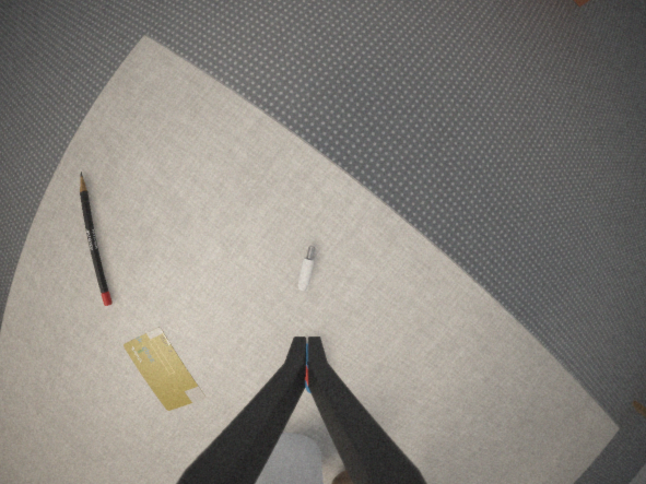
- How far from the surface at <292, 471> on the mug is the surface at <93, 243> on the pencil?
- About 27.9 centimeters.
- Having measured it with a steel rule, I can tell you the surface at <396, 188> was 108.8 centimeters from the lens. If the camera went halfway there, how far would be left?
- 54.4 centimeters.
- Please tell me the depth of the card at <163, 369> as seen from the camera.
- About 27.4 centimeters.
